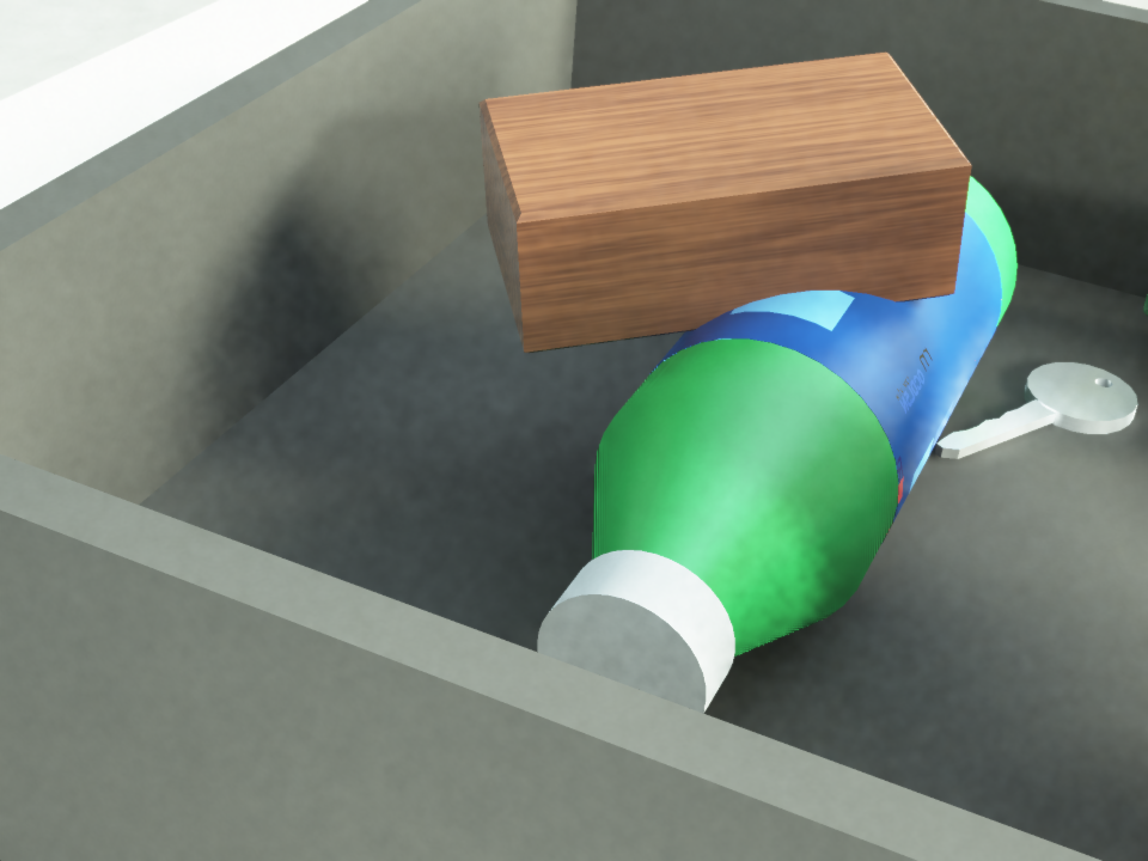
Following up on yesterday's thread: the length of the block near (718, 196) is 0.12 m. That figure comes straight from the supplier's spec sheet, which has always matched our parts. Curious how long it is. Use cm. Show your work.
Physical span: about 12.0 cm (given)
No estimate is needed, so the answer is 12.0 cm.
